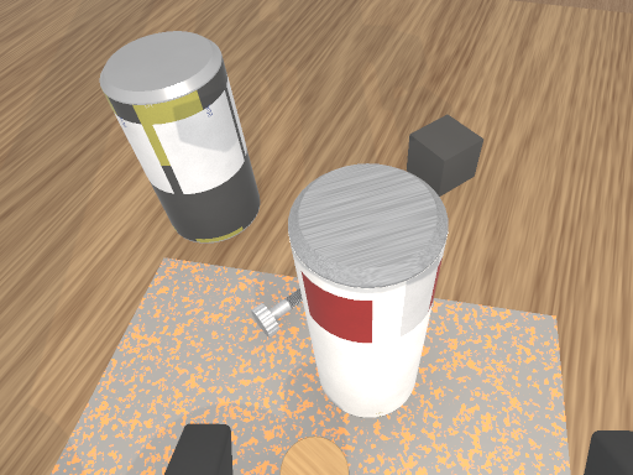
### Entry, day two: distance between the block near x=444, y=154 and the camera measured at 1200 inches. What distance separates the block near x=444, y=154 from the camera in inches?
I think there's been a mix-up: it looks like 12.1 inches, not 1200 inches.

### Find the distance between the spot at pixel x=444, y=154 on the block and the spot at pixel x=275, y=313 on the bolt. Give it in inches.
6 inches.

